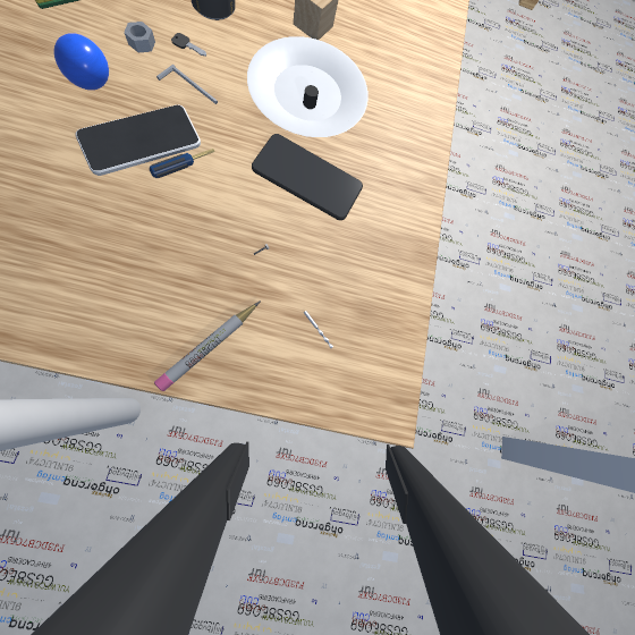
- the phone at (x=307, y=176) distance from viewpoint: 18 inches
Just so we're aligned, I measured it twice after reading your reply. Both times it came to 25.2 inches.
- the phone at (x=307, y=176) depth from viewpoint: 25.2 inches
